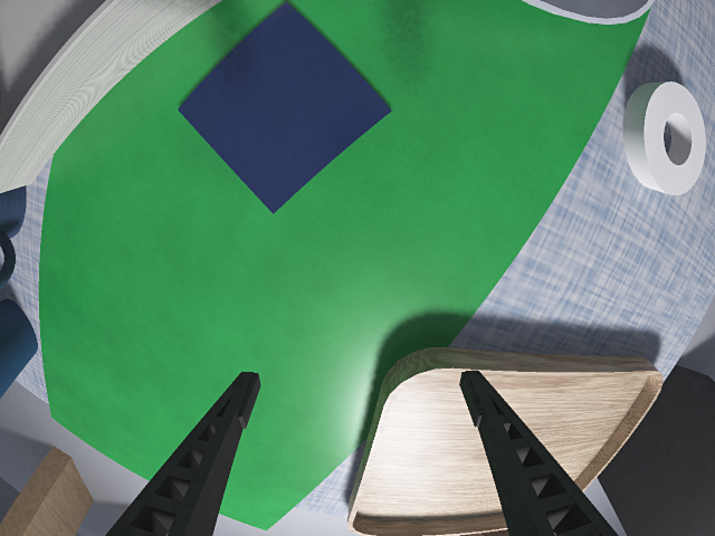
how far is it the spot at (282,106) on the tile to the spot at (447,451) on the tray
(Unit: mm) The spot at (282,106) on the tile and the spot at (447,451) on the tray are 258 millimeters apart.
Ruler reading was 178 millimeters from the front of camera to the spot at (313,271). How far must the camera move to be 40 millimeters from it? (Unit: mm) That comes to 138 millimeters.
